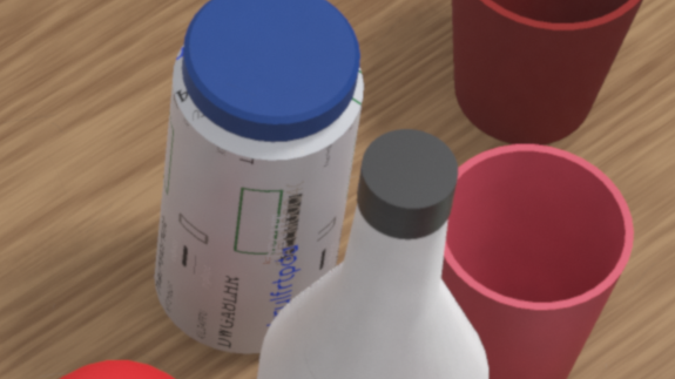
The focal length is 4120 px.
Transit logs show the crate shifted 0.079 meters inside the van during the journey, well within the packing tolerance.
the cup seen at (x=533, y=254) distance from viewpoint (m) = 1.58
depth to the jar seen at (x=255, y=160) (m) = 1.47
